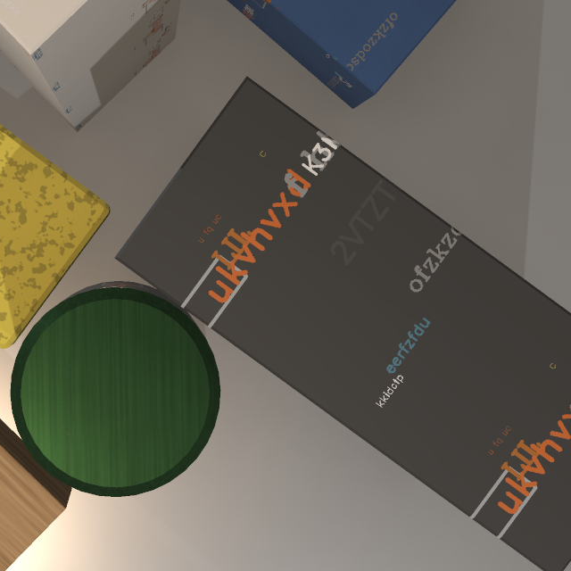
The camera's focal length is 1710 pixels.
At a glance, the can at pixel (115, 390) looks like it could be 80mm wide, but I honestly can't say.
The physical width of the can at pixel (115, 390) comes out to 74mm.
